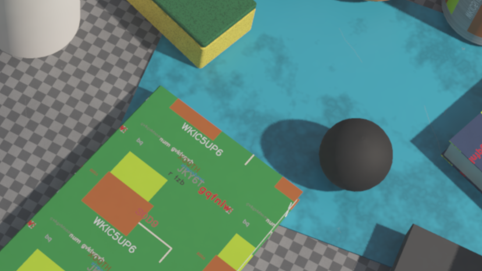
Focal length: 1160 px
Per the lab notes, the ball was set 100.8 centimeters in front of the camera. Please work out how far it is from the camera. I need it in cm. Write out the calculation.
Depth = 100.8 cm (as stated)
So the depth is 100.8 cm.
